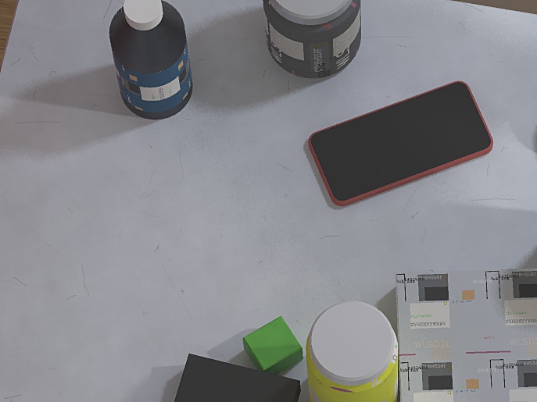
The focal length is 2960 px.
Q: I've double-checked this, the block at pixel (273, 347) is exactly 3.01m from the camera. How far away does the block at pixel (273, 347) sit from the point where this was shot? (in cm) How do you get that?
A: Depth = 301.0 cm (as stated)
So the depth is 301.0 cm.
